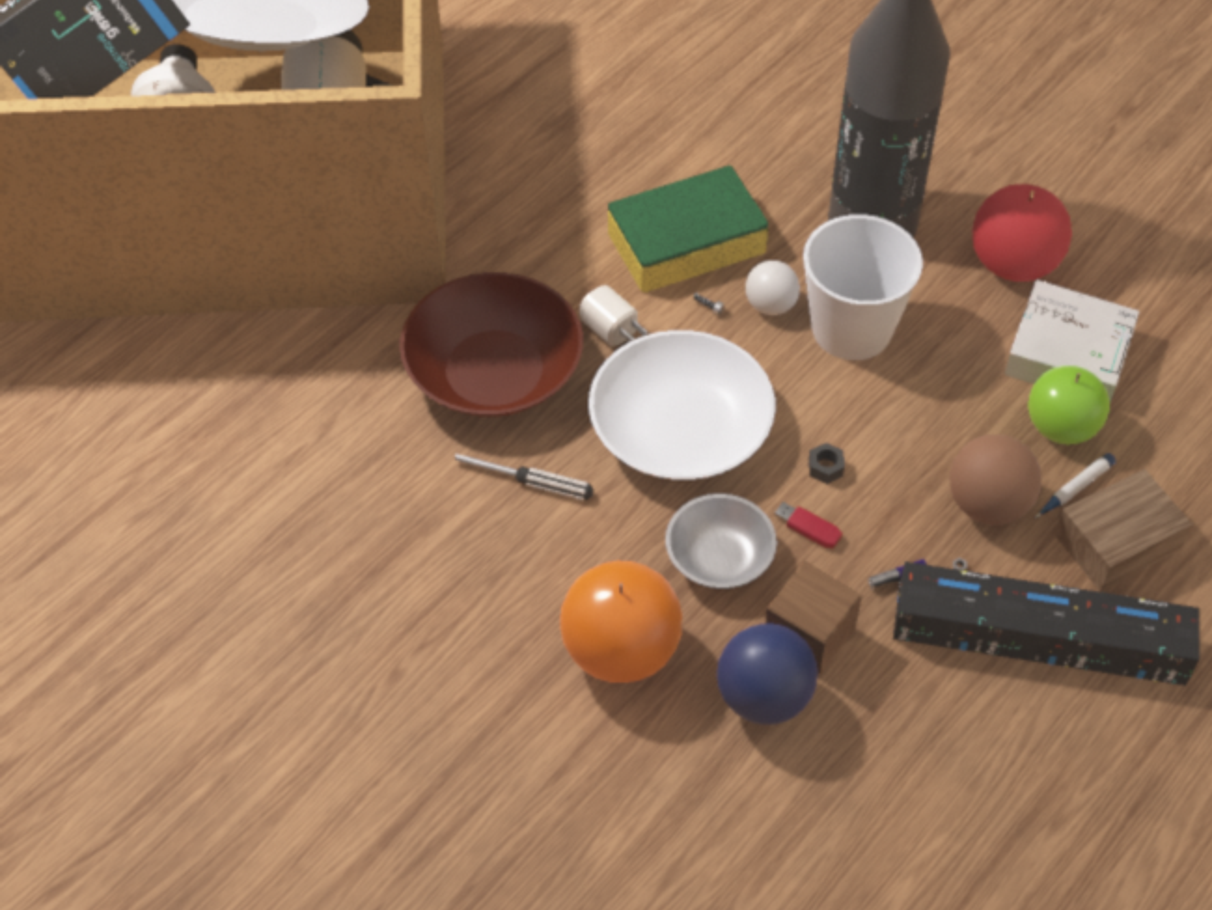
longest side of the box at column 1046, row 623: 0.21 metres
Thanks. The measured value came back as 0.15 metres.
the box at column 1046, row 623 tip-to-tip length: 0.15 metres
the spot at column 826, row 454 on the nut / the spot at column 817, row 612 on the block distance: 0.12 metres
